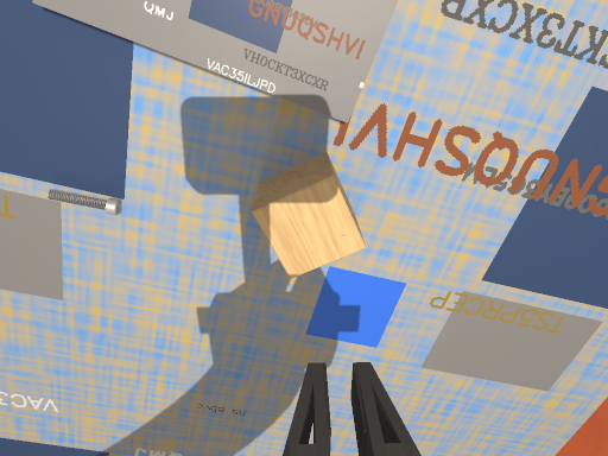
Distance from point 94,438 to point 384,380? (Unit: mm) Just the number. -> 250
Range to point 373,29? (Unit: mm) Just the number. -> 177
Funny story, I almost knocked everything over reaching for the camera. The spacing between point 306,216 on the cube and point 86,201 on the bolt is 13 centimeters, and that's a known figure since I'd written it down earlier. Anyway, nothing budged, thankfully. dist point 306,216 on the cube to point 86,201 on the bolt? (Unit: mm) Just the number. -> 130
